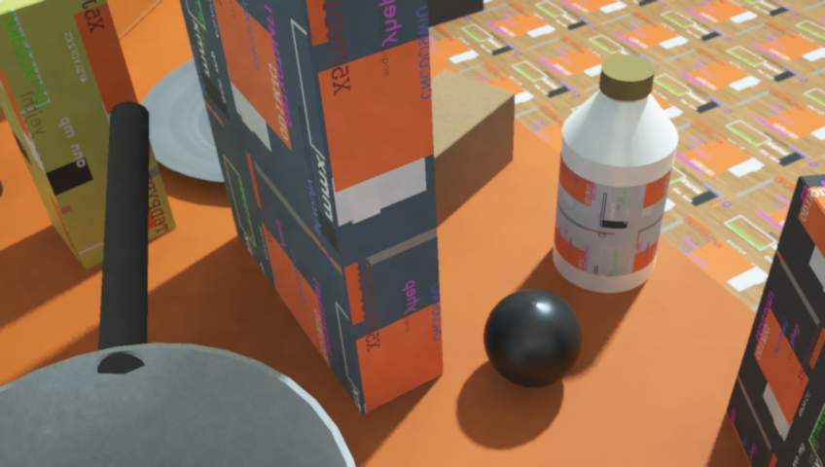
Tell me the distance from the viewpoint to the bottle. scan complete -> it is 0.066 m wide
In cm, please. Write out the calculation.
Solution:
Real size ≈ 6.6 cm (from the question)
Edges: (559, 164), (670, 182)
Size in the image = √((670 − 559)² + (182 − 164)²) = 112 px
Focal length ≈ 850 px
Depth = focal length × real size / size in the image = 850 × 6.6 / 112 = 50.1 cm
